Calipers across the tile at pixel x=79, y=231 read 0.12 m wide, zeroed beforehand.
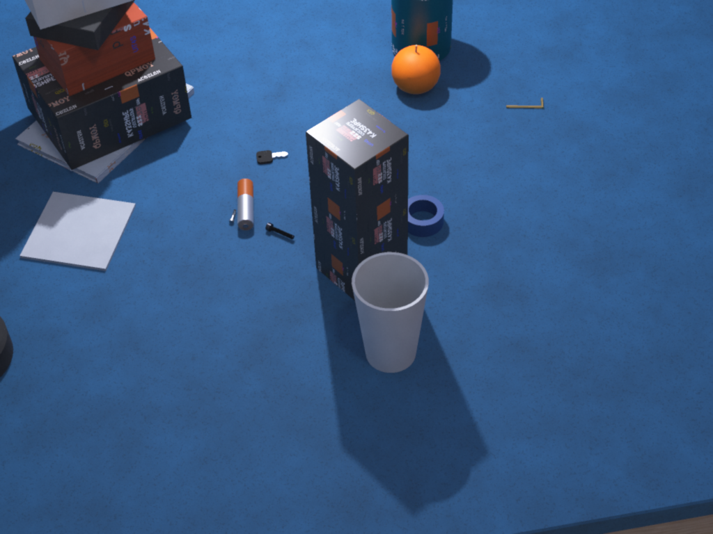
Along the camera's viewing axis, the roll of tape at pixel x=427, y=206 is 1.66 m out.
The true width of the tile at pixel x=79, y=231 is 0.12 m.
